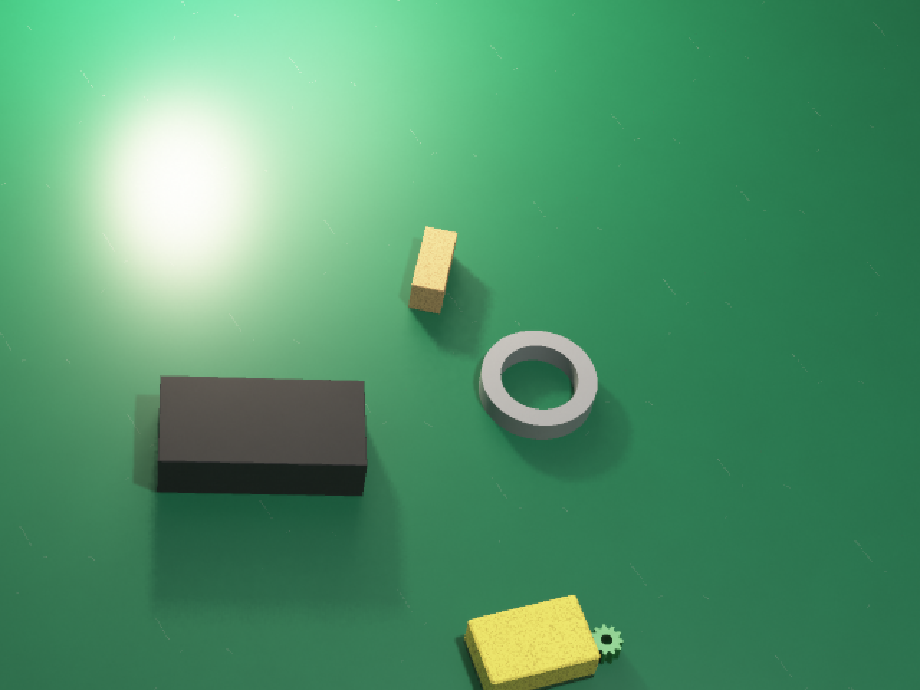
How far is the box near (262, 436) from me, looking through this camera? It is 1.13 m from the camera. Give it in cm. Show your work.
Depth = 113.0 cm, as given
Answer: 113.0 cm
